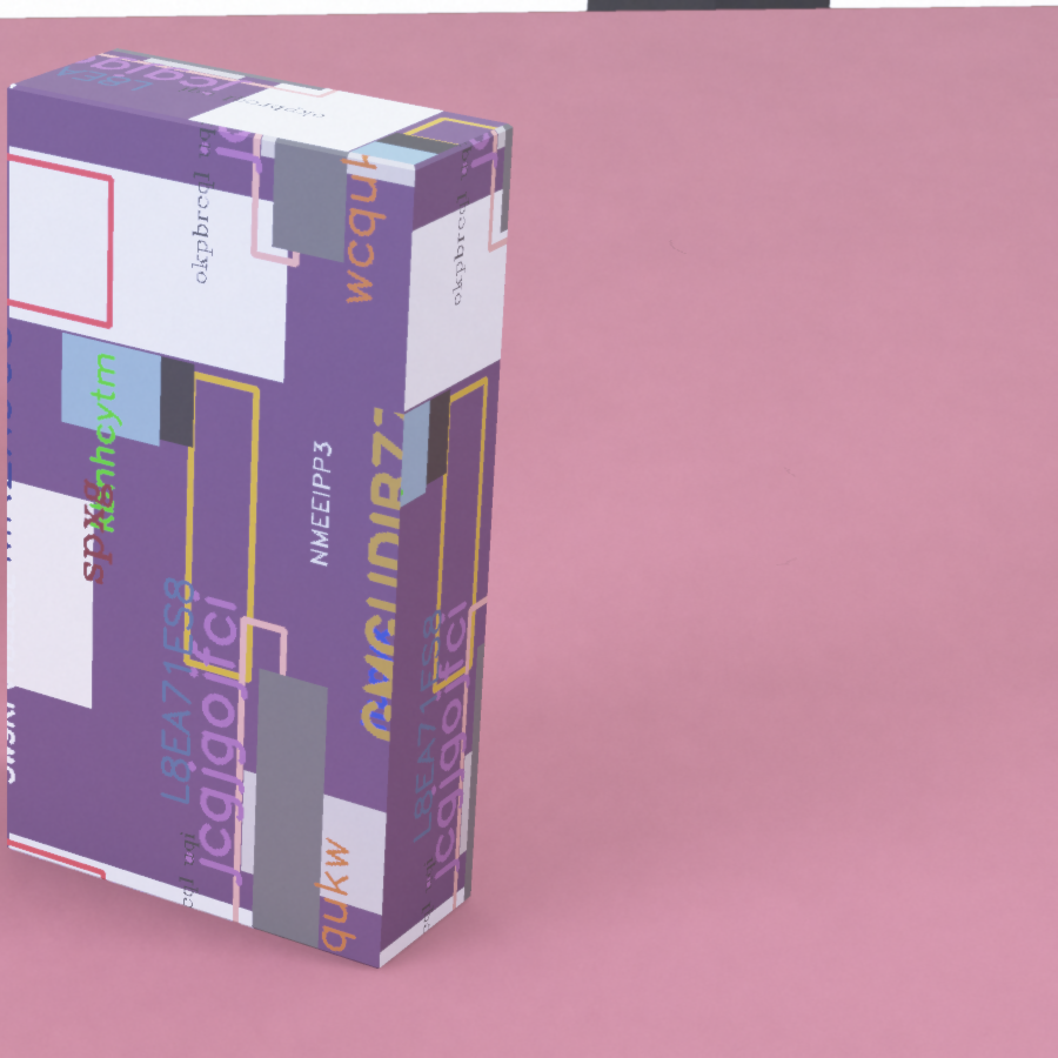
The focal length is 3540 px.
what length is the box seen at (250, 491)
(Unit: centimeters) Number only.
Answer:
17.3
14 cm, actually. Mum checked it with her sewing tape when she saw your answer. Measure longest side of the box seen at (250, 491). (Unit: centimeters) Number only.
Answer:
14
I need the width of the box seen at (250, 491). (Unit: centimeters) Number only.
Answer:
8.1
